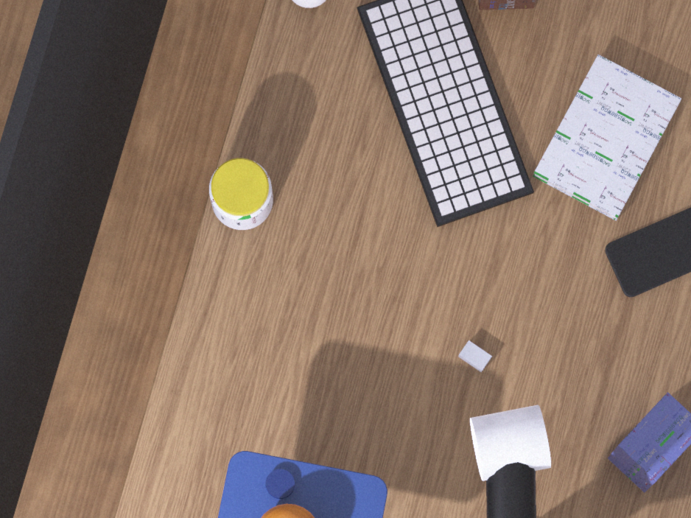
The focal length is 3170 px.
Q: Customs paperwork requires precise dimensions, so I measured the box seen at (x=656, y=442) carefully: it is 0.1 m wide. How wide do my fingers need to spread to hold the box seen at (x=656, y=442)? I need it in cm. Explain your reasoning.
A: Actual size ≈ 10.0 cm (given)
There's nothing to calculate: the width is 10.0 cm.
